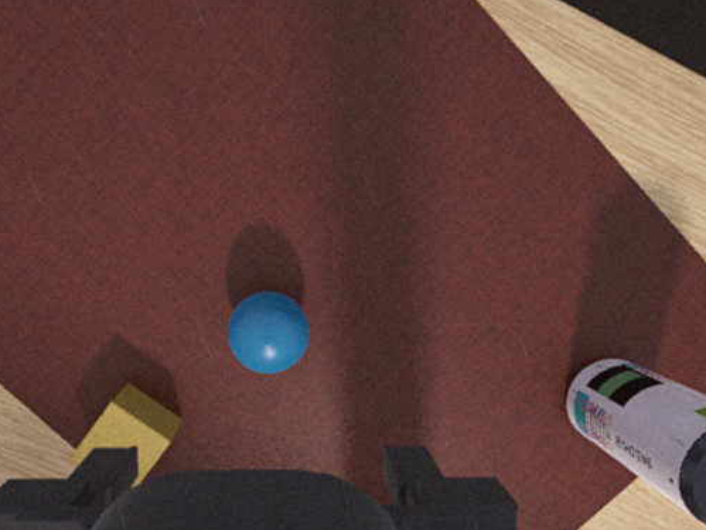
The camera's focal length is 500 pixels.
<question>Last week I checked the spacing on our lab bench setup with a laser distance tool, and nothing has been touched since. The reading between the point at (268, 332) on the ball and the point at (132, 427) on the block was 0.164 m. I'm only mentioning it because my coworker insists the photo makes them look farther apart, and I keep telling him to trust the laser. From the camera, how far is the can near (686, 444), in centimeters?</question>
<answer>40.3</answer>
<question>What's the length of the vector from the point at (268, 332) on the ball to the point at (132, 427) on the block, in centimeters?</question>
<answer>16.4</answer>
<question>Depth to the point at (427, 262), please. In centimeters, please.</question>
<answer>52.5</answer>
